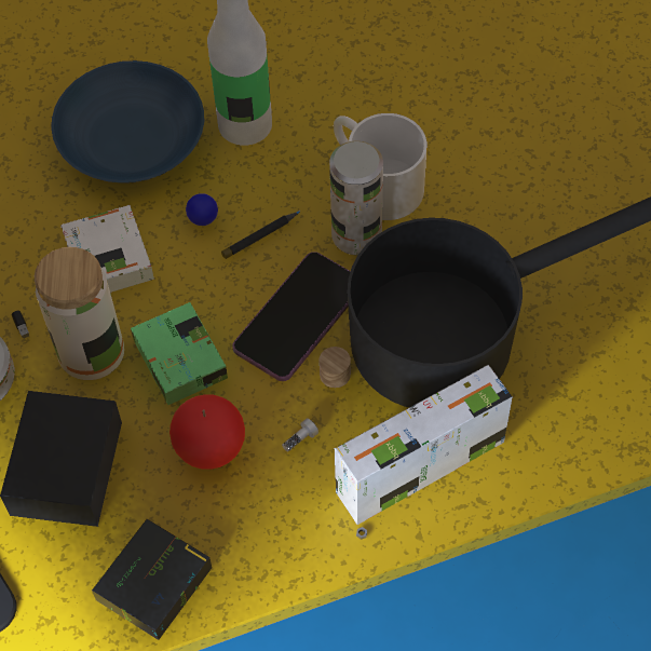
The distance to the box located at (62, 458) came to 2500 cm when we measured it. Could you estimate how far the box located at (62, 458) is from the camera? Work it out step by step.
2500 cm can't be right, so I'll go by the picture.
Physical size ≈ 9.4 cm
Opposite edges: (13, 446), (110, 469)
Apparent size = sqrt((110 - 13)^2 + (469 - 446)^2) = 100 px
Focal length ≈ 1560 px
Distance = focal length * physical size / apparent size = 1560 * 9.4 / 100 = 146.6 cm
